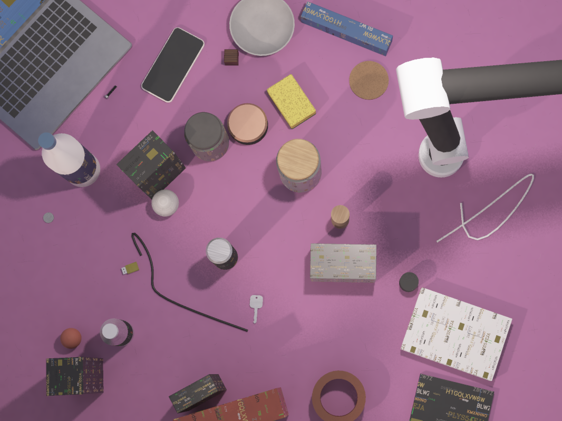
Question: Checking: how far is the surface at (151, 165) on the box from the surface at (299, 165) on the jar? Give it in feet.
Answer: 1

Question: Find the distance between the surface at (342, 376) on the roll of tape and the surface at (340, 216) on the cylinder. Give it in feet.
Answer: 1.1

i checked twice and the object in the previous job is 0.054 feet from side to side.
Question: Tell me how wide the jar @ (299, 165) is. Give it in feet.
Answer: 0.3

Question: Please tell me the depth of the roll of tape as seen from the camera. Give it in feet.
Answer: 7.5

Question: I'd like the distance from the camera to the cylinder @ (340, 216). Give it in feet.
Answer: 7.6

